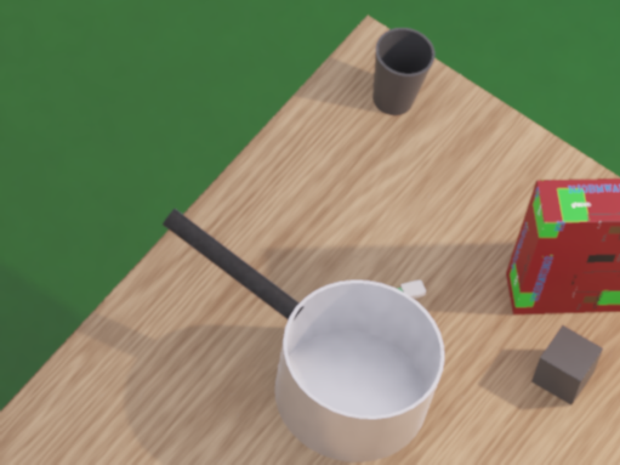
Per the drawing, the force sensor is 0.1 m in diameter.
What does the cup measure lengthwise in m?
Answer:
~0.1 m
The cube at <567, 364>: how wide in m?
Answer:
~0.06 m
